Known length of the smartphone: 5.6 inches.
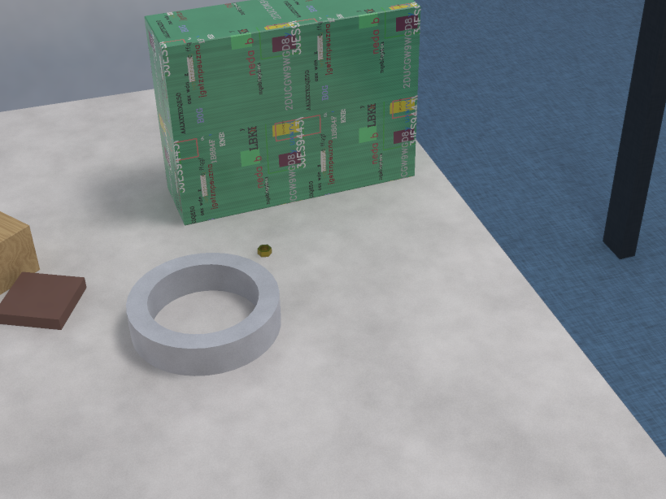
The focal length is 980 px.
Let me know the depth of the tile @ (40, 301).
27.4 inches

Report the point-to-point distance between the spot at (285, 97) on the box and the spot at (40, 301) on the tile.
9.3 inches

